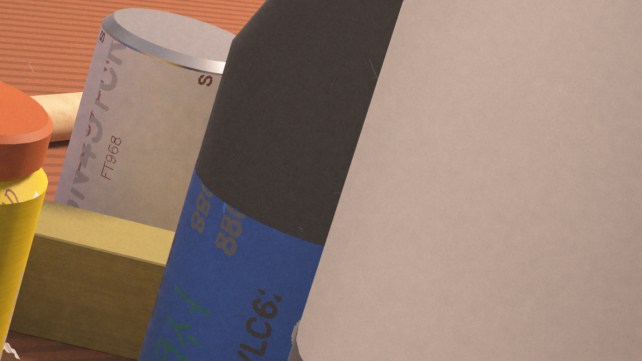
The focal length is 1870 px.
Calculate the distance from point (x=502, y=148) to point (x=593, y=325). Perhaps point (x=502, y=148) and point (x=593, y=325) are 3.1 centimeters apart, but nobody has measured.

Around 3.9 centimeters.

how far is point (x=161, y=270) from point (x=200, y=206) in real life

Straight line: 23.8 centimeters.

